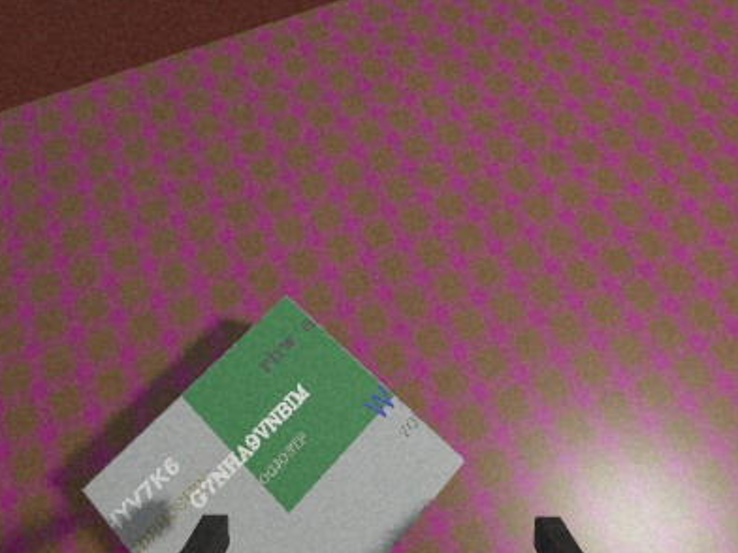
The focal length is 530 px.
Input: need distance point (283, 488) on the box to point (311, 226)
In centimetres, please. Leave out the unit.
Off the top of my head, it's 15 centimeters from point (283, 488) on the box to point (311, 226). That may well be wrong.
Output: 15.7
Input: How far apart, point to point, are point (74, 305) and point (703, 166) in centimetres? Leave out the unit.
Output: 37.1
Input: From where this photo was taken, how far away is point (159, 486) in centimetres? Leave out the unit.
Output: 18.9
